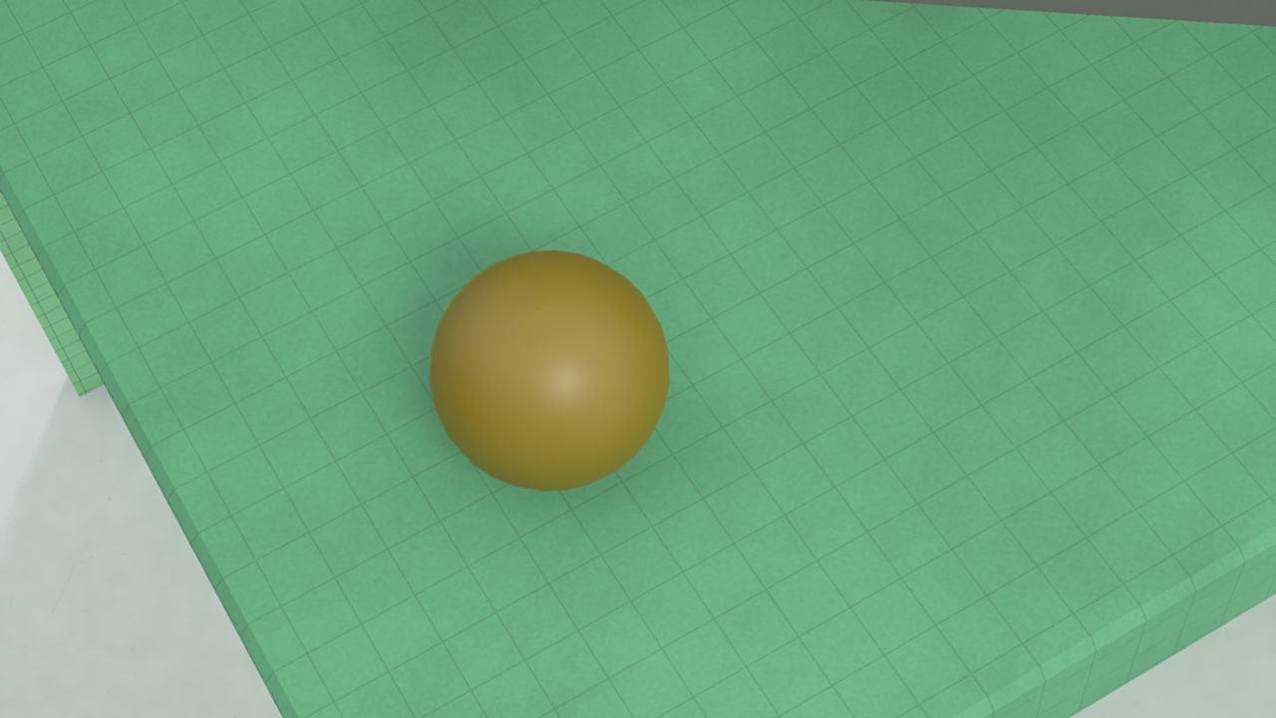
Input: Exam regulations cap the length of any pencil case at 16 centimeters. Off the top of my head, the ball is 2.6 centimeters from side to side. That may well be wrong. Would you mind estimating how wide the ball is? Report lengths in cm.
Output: 3.9
